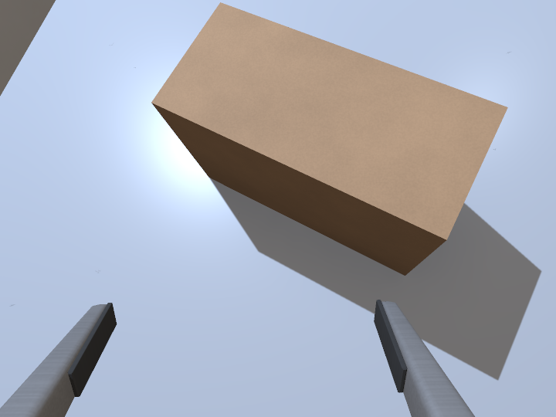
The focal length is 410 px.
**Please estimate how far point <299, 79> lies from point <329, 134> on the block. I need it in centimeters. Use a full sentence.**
The straight-line distance between point <329, 134> on the block and point <299, 79> is 2.7 centimetres.

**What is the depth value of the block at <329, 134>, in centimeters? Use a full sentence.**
The camera sees the block at <329, 134> at a depth of 15 centimetres.

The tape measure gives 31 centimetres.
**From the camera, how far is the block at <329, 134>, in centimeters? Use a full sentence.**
In camera coordinates, the block at <329, 134> has a depth of 31 centimetres.

